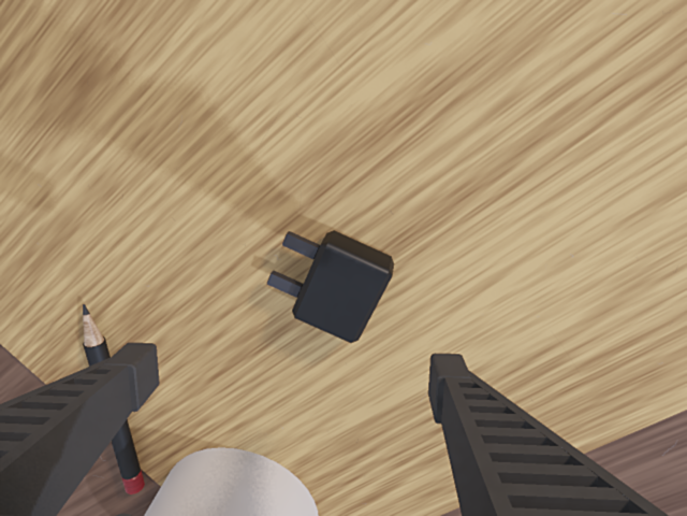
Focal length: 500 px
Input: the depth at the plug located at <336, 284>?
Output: around 22.1cm
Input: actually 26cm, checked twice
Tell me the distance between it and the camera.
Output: 26cm
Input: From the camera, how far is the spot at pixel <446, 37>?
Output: around 22.6cm
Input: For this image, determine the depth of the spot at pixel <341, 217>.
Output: around 26.9cm
